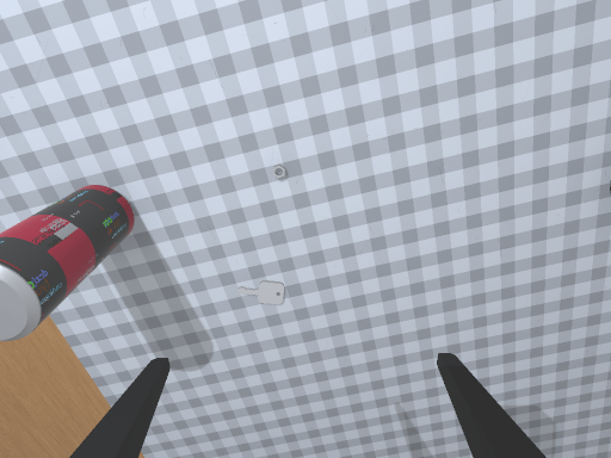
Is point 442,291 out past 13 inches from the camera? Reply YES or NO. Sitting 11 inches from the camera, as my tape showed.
NO
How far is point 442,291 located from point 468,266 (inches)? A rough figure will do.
It comes to 1 inch.
